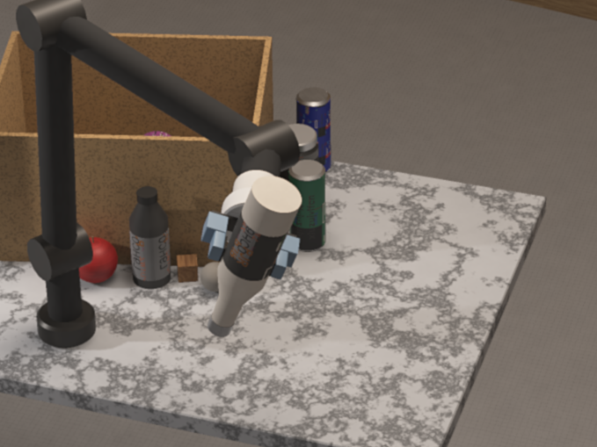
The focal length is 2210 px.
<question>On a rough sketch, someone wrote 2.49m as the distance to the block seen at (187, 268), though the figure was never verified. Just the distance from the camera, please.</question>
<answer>3.19m</answer>
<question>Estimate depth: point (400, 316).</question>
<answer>3.14m</answer>
